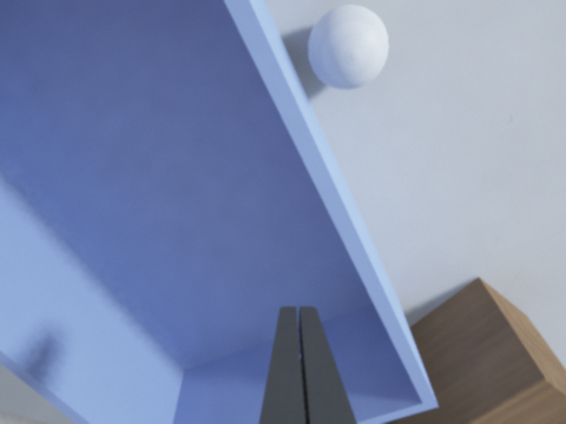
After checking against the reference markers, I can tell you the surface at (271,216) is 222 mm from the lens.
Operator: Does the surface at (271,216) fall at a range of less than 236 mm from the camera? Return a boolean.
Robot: true
